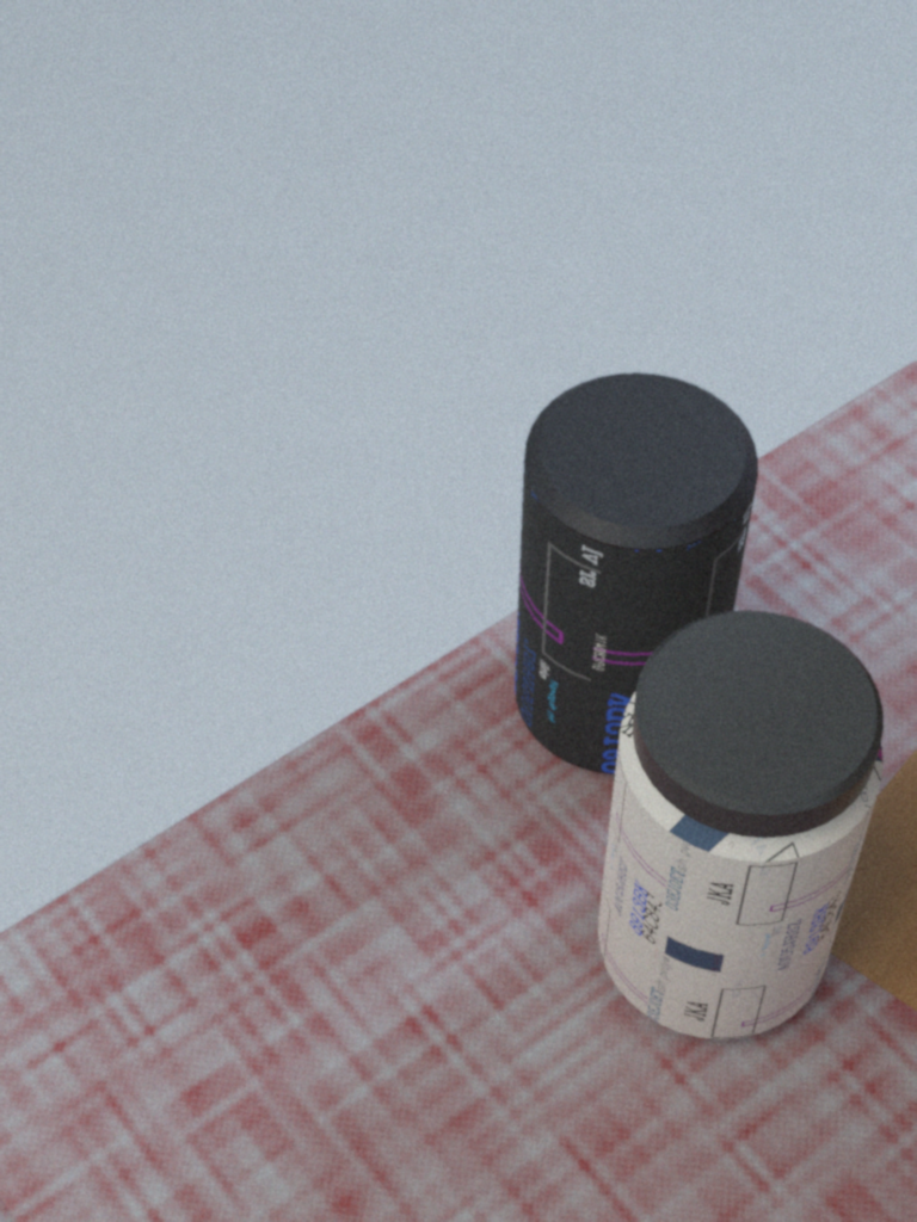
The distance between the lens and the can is 57.7 centimeters.
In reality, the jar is 6.7 centimeters wide.
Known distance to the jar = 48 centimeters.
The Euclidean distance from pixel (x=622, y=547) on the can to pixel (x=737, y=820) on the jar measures 8.5 centimeters.
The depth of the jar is 48 centimeters.
